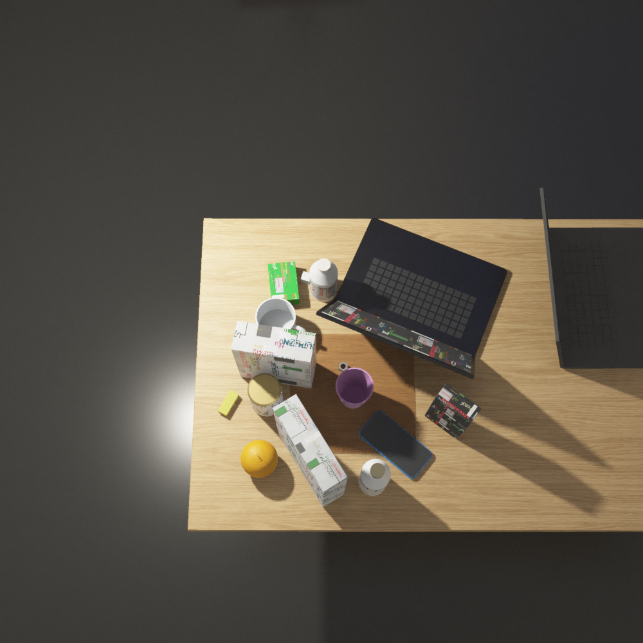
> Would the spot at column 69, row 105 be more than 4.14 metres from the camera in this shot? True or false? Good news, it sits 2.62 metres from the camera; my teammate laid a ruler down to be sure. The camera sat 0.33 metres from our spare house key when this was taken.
false
